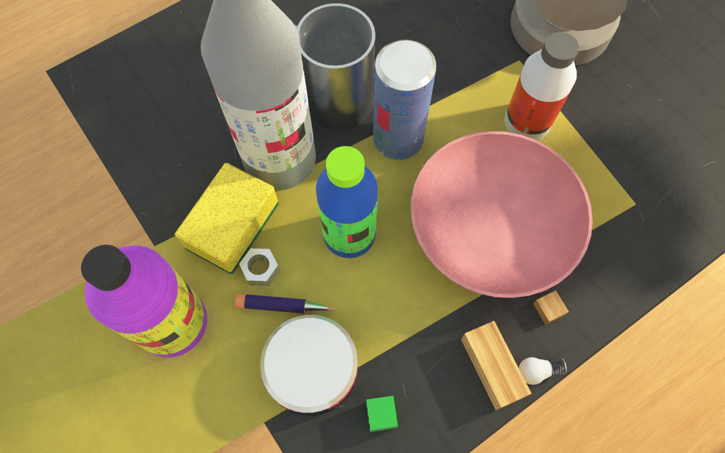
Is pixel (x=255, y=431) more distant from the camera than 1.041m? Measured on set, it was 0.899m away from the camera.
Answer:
No
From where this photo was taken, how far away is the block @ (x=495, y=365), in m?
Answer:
0.412
